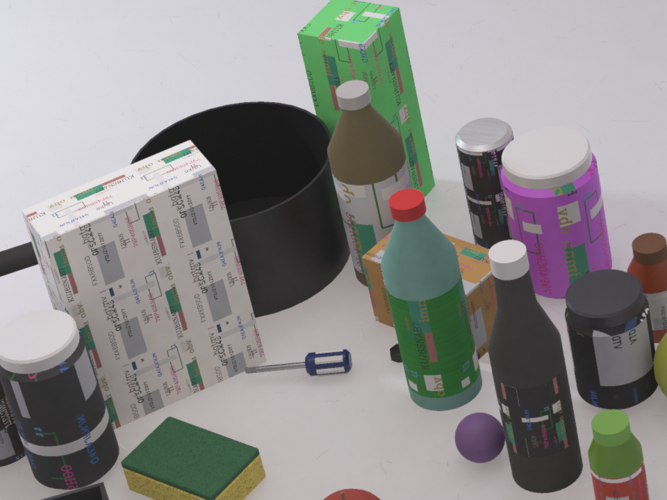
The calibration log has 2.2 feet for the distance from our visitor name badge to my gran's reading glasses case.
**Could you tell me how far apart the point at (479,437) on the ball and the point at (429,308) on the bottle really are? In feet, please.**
approx. 0.4 feet

